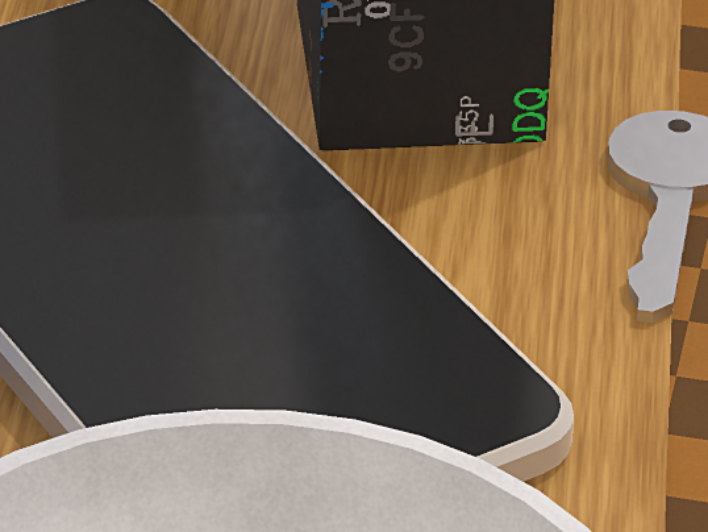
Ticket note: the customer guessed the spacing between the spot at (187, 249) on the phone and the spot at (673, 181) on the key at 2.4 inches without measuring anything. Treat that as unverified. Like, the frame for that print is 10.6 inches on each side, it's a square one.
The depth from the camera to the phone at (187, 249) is 21.5 inches.
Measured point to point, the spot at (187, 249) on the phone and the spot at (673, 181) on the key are 3.3 inches apart.
